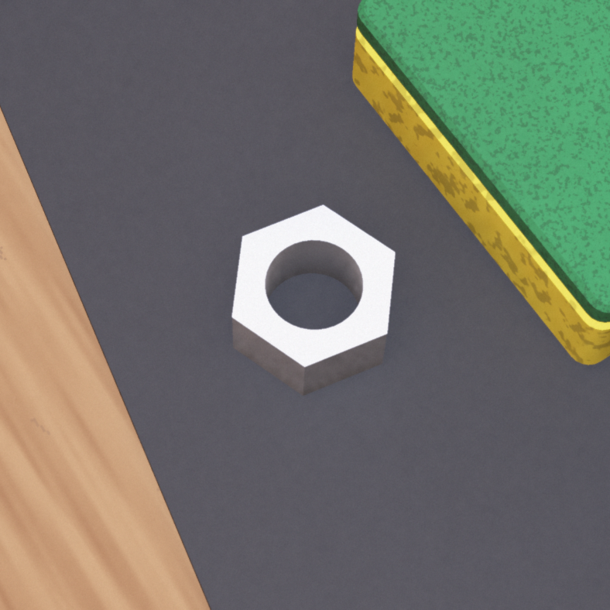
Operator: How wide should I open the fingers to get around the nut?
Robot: 26 mm.
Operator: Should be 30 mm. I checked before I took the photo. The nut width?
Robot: 30 mm.
